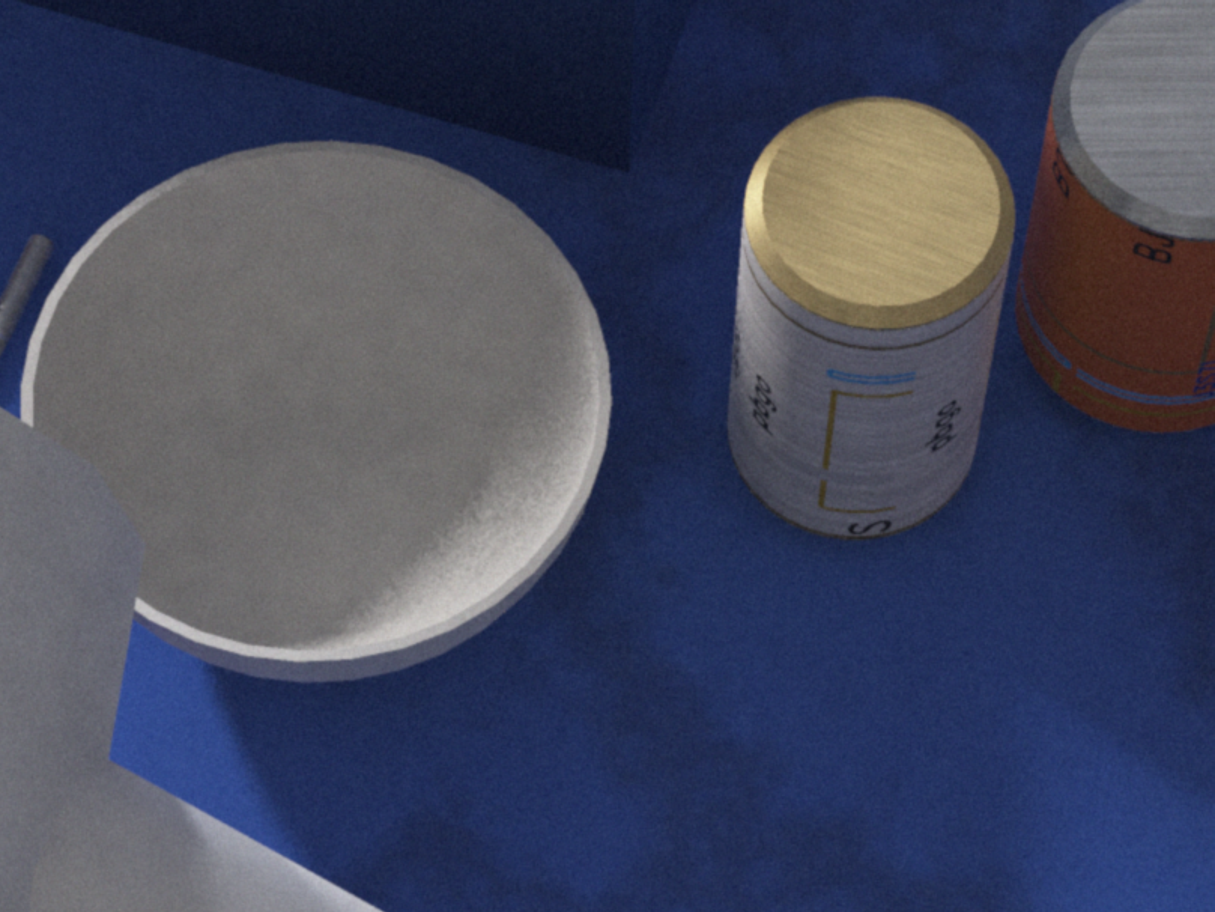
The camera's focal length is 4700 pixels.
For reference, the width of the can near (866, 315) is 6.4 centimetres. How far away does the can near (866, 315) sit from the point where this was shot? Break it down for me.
Real size = 6.4 cm, as given
Edge pixels: (736, 302), (995, 334)
Size in pixels = sqrt((995 - 736)^2 + (334 - 302)^2) = 261 px
Depth = focal length * real size / size in pixels = 4700 * 6.4 / 261 = 115.2 cm
